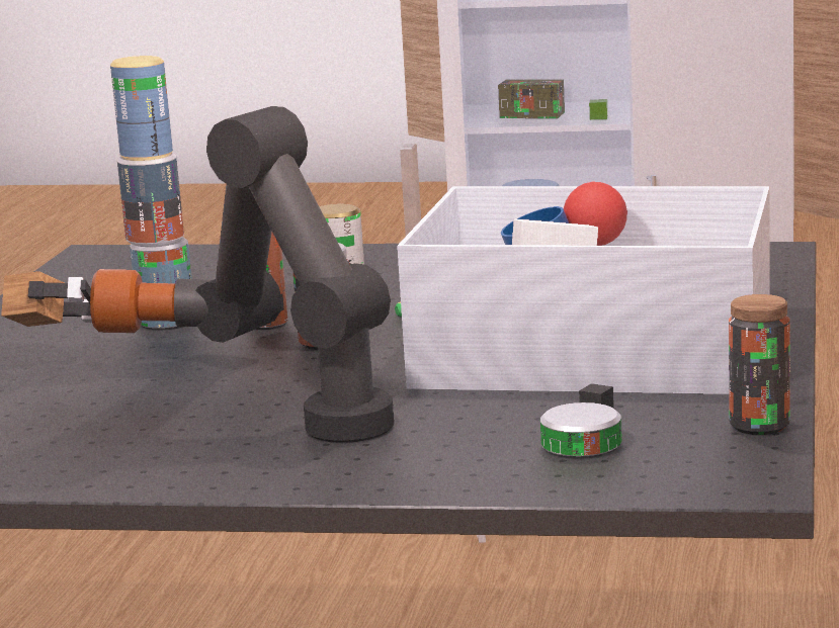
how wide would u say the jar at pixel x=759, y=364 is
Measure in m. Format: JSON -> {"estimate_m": 0.06}
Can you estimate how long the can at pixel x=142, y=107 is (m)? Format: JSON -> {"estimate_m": 0.13}
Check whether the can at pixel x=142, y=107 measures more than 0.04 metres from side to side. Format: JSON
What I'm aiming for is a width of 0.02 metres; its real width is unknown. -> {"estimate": true}
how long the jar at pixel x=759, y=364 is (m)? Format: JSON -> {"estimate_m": 0.15}
